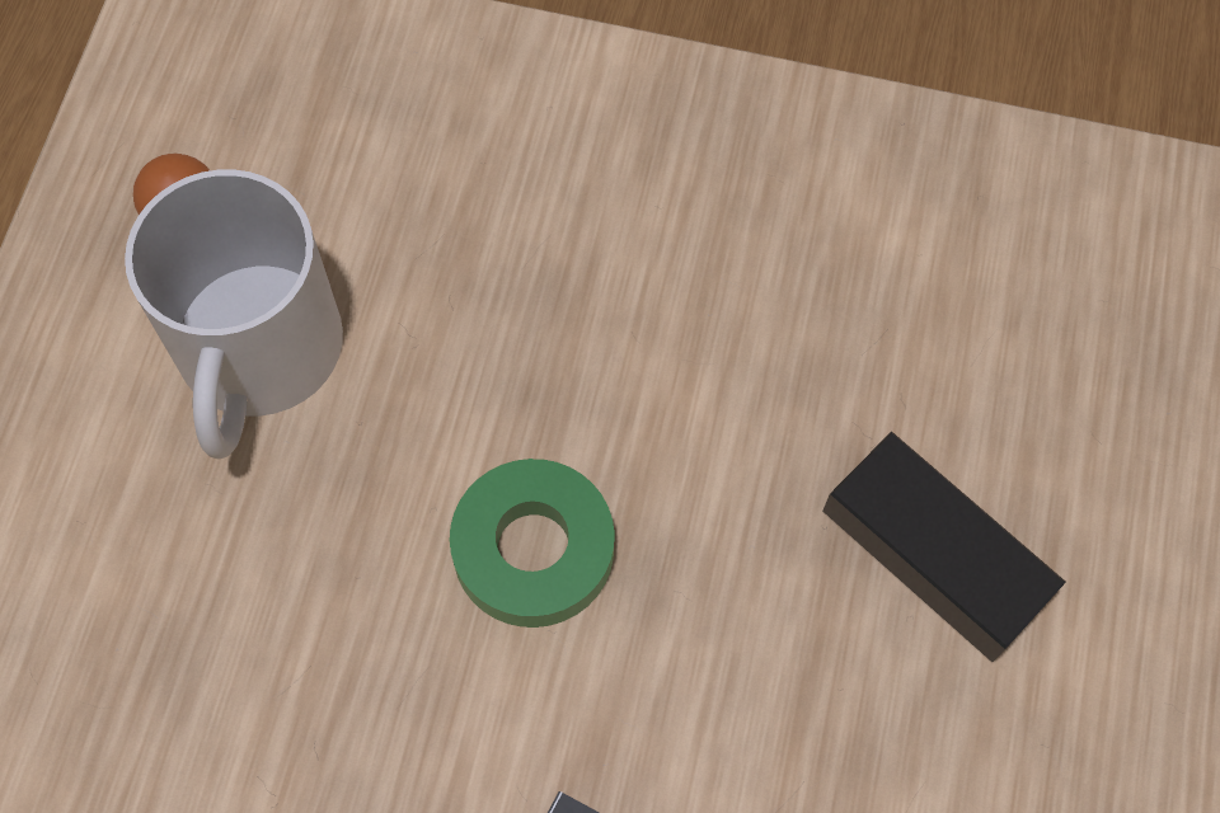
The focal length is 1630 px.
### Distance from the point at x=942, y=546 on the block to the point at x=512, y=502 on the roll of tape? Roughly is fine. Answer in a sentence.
I get 19 cm.

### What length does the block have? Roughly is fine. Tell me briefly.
Estimated 10 cm.

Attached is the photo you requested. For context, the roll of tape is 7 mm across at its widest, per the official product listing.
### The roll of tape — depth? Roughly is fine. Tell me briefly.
Maybe 72 cm.

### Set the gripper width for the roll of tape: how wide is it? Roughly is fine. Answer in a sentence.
That 7 mm doesn't fit this picture. I'd estimate 7 cm.

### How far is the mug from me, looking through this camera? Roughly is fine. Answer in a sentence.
The mug sits about 77 cm away.

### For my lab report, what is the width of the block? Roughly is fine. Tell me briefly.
Around 5 cm, I'd say.

